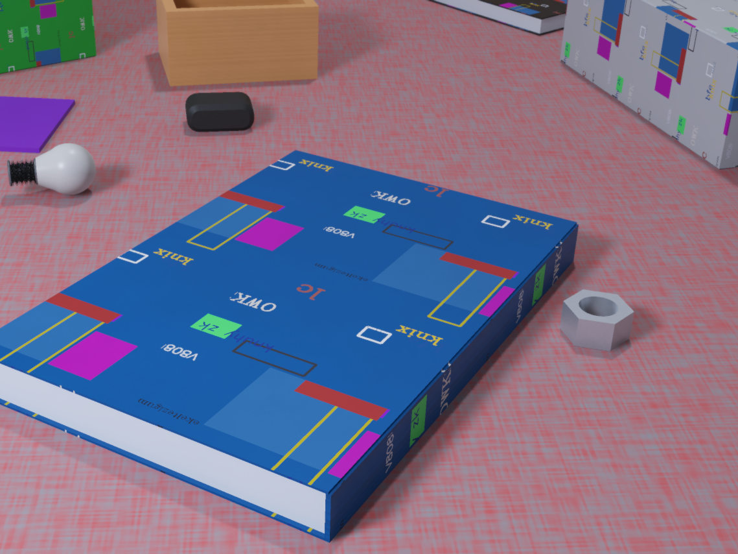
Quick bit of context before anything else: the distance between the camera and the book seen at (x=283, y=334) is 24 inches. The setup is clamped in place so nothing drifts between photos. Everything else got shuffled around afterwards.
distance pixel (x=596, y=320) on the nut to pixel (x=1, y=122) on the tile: 20.9 inches
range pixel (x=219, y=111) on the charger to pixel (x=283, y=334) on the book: 14.3 inches
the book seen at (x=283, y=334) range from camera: 24 inches
